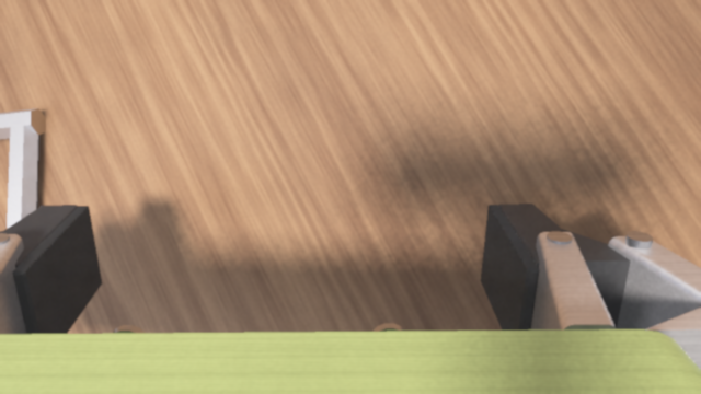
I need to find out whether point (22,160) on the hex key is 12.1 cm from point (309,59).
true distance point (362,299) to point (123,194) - 7.7 cm
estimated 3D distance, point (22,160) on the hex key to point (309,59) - 8.8 cm
